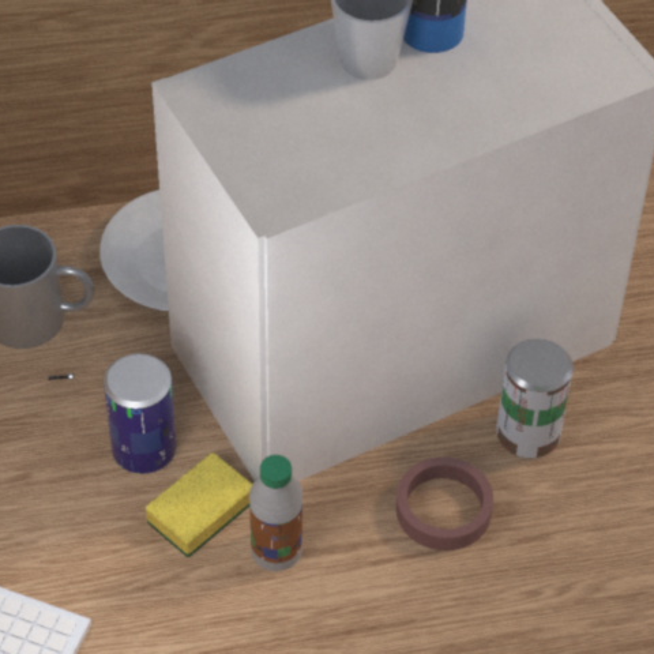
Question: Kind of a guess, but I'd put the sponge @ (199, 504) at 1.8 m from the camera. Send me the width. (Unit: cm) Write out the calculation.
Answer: Depth ~ 198.3 cm
Opposite edges: (178, 478), (221, 529)
Span in the image = sqrt((221 - 178)**2 + (529 - 478)**2) = 67 px
Focal length ~ 2010 px
Physical span = depth * span in the image / focal length = 198.3 * 67 / 2010 = 6.6 cm
